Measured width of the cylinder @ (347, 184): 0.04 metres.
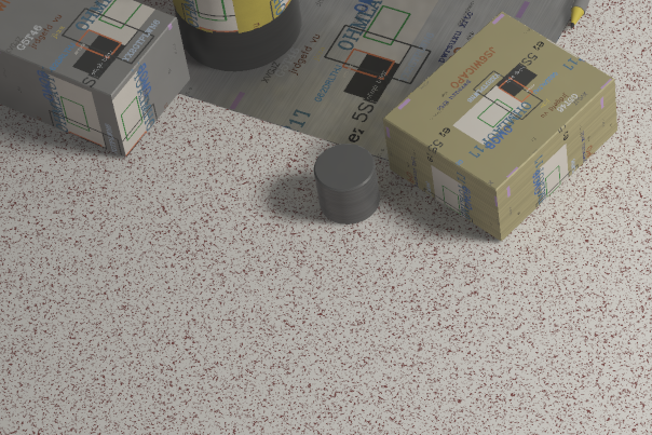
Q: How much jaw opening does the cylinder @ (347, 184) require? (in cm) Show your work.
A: True size ≈ 4.0 cm (from the question)
There's nothing to calculate: the width is 4.0 cm.
